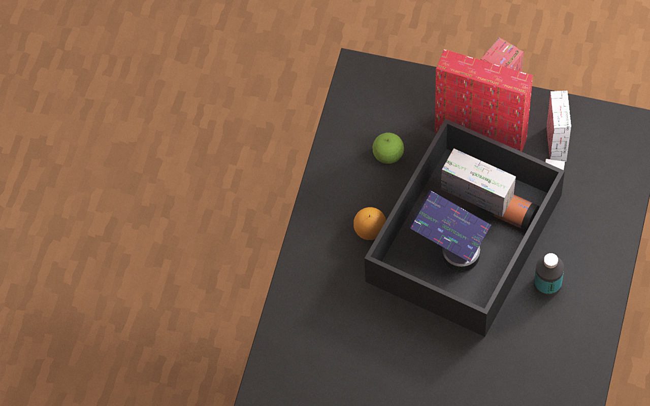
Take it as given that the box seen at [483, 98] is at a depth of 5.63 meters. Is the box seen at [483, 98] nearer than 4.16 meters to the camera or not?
No
